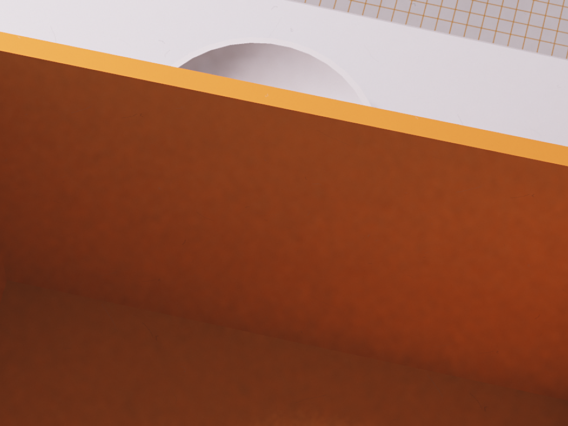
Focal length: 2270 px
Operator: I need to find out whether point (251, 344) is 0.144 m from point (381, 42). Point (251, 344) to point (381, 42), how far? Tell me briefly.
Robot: About 0.172 m apart.
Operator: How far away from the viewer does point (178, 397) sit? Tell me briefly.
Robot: About 1.016 m.
